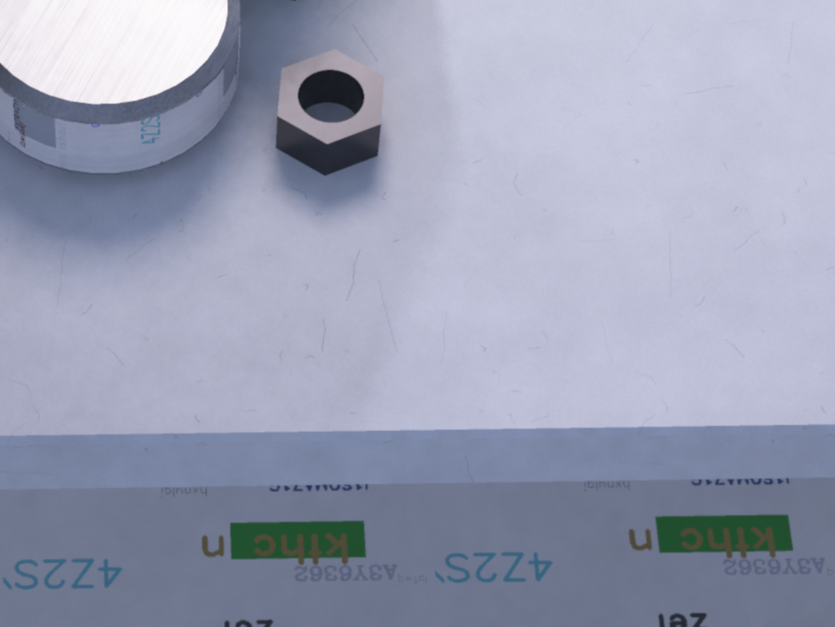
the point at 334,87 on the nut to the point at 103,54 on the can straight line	77 millimeters.
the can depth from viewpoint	939 millimeters.
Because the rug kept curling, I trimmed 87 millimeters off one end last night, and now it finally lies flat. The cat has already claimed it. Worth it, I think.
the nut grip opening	32 millimeters.
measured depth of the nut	967 millimeters.
